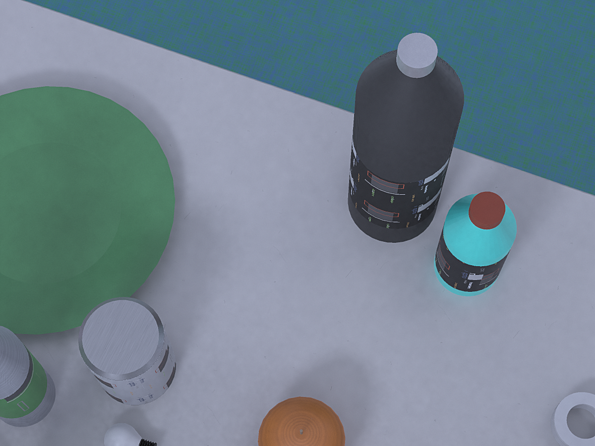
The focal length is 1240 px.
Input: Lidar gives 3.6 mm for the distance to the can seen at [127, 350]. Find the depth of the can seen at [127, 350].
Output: It looks closer to 1063 mm, so I'd double-check that 3.6 mm.
